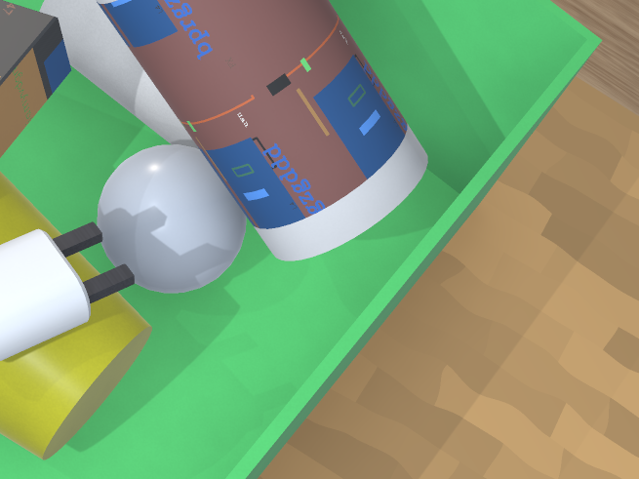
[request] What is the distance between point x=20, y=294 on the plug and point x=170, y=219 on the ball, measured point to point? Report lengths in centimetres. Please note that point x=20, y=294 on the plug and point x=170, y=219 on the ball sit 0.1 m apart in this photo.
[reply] 10cm
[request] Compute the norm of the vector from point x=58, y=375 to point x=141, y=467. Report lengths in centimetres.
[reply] 8cm
